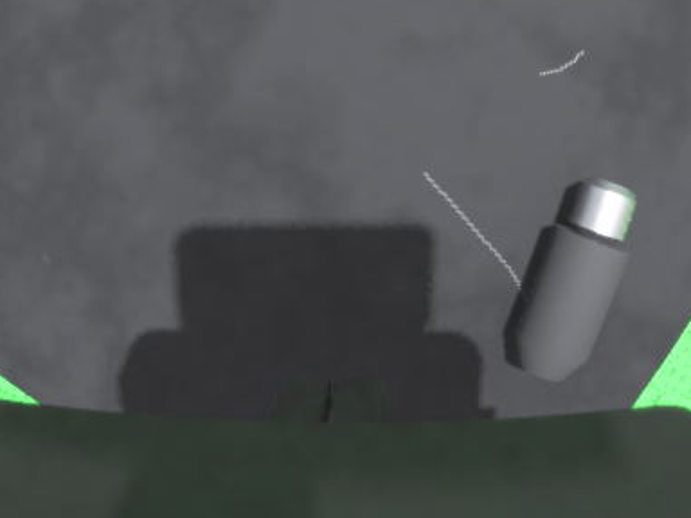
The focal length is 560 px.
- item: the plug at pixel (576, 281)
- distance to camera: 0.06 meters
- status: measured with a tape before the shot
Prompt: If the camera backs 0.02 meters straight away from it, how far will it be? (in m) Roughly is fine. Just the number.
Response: 0.08

